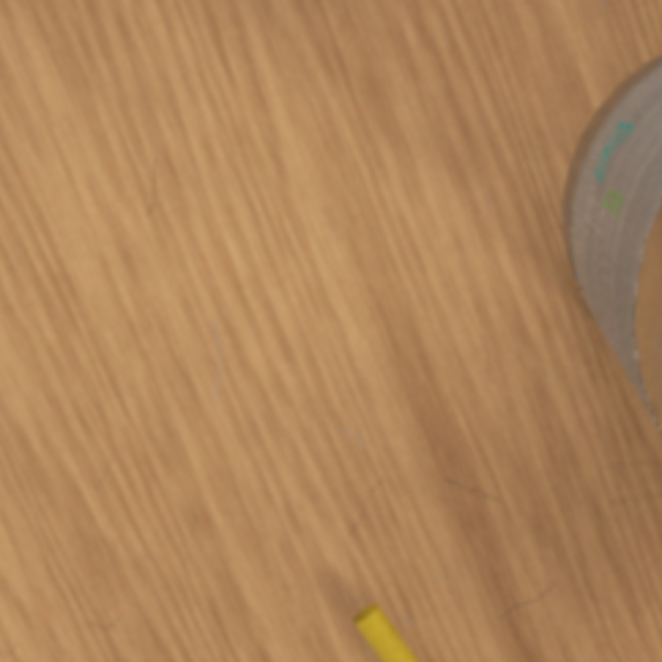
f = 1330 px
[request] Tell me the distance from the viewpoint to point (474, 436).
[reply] 218mm
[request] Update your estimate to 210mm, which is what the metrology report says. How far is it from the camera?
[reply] 210mm
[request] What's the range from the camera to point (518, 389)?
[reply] 208mm
